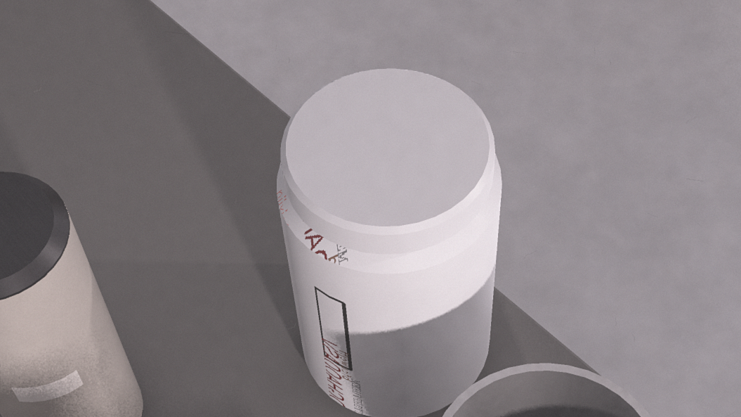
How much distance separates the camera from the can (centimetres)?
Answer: 42.9
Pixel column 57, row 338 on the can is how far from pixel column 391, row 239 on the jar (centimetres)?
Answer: 12.1
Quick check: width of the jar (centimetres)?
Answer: 7.7
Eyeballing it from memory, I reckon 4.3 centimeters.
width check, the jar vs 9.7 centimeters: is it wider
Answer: no
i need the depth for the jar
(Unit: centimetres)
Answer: 41.2
